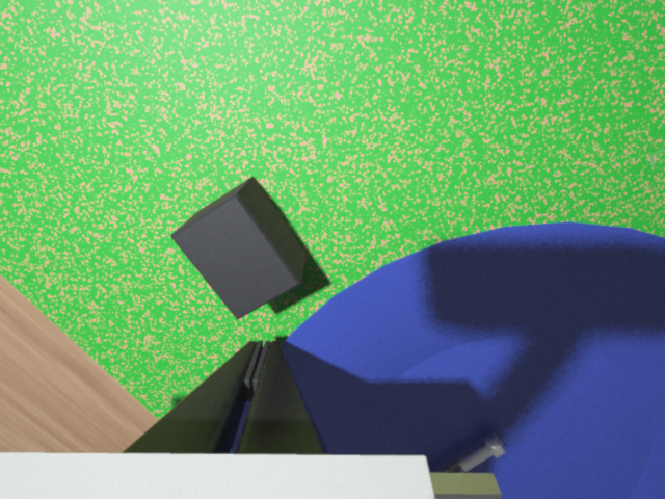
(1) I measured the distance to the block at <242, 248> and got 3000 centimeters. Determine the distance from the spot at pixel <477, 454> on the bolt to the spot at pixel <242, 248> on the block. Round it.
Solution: 14 centimeters.
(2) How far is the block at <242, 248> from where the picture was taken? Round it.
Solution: I think there's been a mix-up: it looks like 13 centimeters, not 3000 centimeters.
